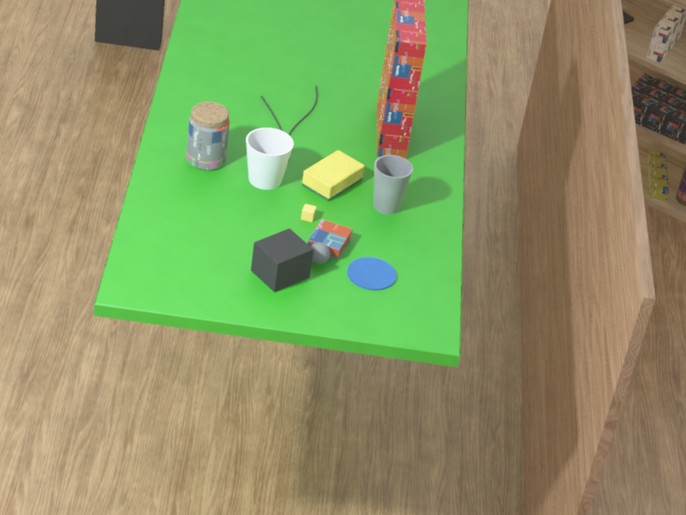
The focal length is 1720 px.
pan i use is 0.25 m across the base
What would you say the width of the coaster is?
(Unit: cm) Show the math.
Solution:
Distance ≈ 313.2 cm
Endpoints: (347, 273), (395, 273)
Apparent span = 395 - 347 = 48 px
Actual span = distance · apparent span / focal length = 313.2 · 48 / 1720 = 8.7 cm
